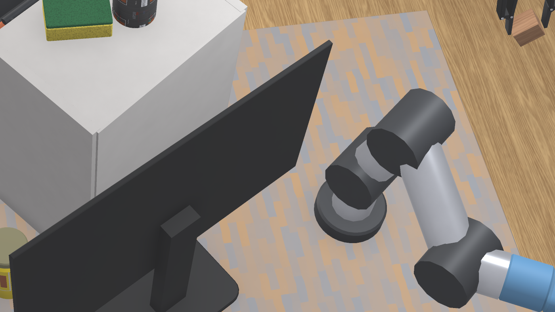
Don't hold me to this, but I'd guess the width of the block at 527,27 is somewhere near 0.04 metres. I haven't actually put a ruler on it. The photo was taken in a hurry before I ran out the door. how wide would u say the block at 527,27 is 0.05 metres
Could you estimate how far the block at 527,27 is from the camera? 1.95 metres
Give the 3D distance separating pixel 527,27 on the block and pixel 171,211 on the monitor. 0.67 metres
